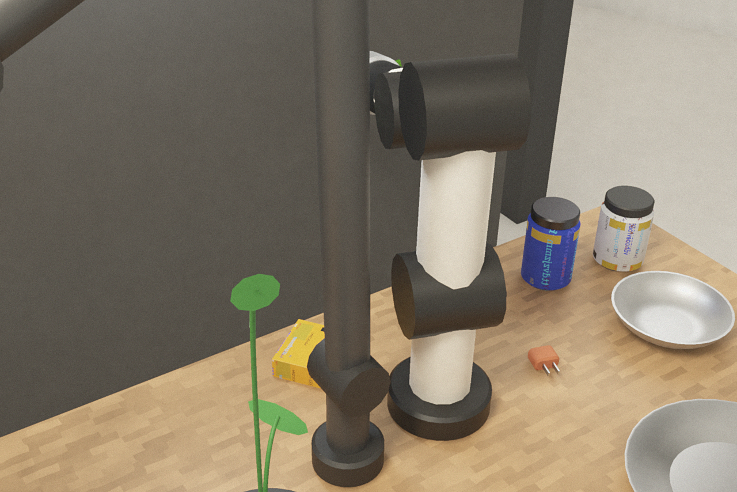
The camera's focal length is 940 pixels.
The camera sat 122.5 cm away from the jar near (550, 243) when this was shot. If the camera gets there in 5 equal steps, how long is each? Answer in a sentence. Going by the figure you gave, it's 24.5 cm.
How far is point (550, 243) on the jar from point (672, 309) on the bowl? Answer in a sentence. In the real scene, point (550, 243) on the jar and point (672, 309) on the bowl are separated by 18.5 cm, point to point.
